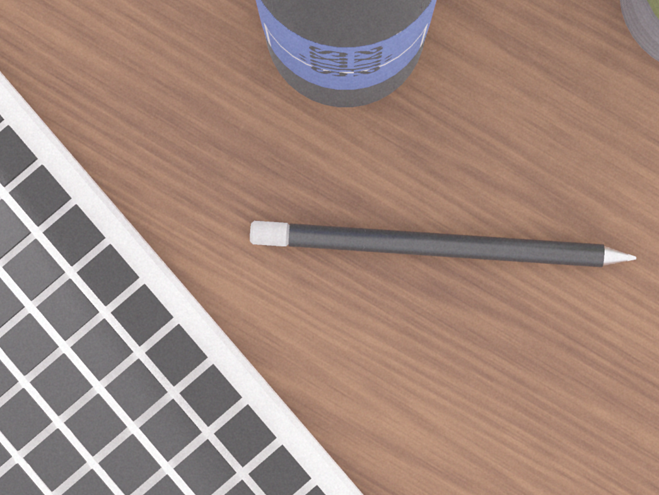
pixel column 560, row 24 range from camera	57 cm
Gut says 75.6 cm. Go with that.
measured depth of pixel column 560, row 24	57 cm
